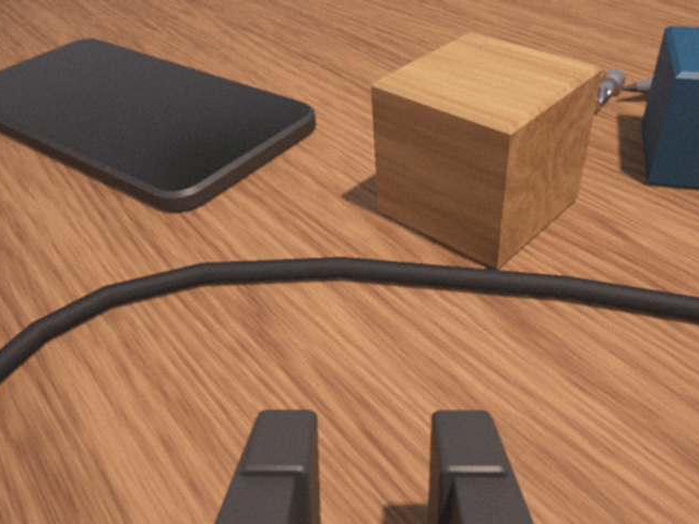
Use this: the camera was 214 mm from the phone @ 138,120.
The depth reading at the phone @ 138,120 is 214 mm.
